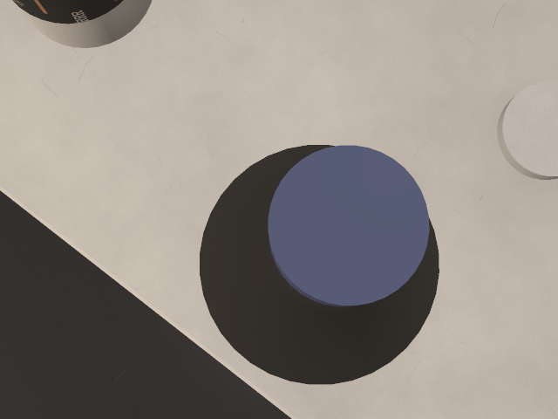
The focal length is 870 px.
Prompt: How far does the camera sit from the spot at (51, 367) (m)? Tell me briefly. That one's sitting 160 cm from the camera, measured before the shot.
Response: Depth: 1.6 m.

